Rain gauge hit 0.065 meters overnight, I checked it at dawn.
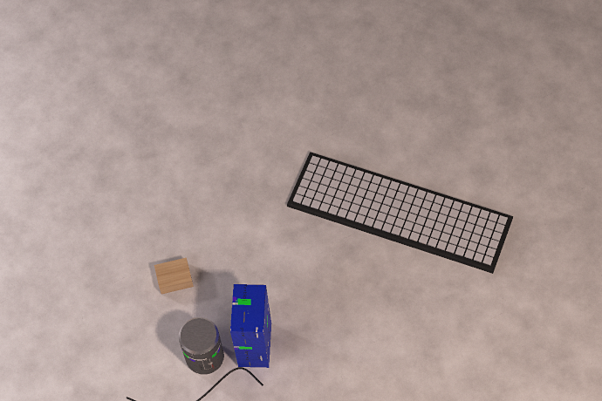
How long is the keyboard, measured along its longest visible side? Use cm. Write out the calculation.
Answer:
Depth: about 238.9 cm
Edges: (298, 178), (503, 245)
Apparent span = sqrt((503 - 298)^2 + (245 - 178)^2) = 216 px
Focal length: about 1200 px
Actual span = depth * apparent span / focal length = 238.9 * 216 / 1200 = 43.0 cm
